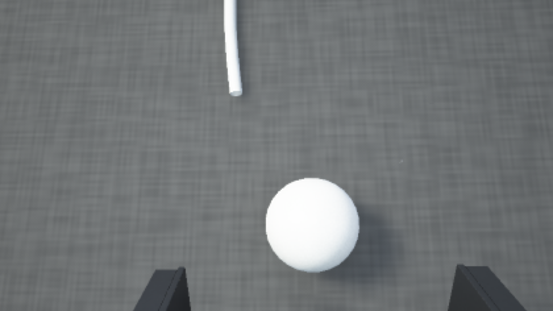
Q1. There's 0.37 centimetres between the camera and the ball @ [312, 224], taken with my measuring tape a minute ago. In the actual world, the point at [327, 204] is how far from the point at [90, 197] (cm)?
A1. 12.2 centimetres.

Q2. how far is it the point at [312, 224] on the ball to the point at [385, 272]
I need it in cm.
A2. 5.7 centimetres.

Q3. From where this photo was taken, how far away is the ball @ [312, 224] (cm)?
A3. It looks closer to 13.2 centimetres, so I'd double-check that 0.37 centimetres.

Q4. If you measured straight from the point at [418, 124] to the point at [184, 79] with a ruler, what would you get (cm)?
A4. 12.4 centimetres.

